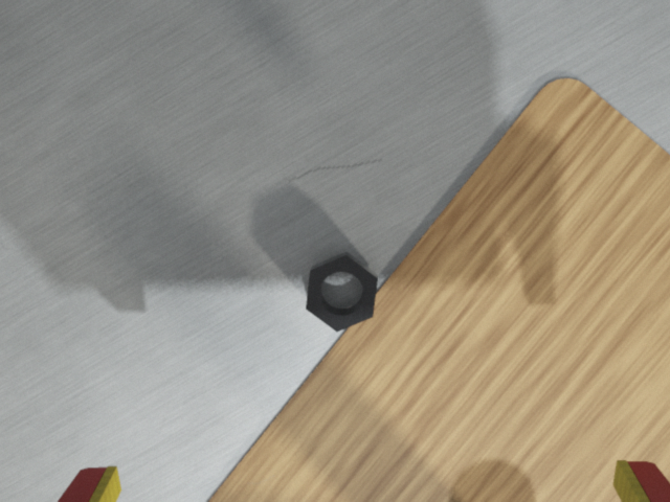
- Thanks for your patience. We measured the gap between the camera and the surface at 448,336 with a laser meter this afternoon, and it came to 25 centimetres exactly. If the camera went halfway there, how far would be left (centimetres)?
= 12.5
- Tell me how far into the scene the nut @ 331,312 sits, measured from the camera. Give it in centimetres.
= 23.8
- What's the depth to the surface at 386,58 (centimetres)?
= 24.2
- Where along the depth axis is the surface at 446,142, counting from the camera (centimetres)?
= 24.4
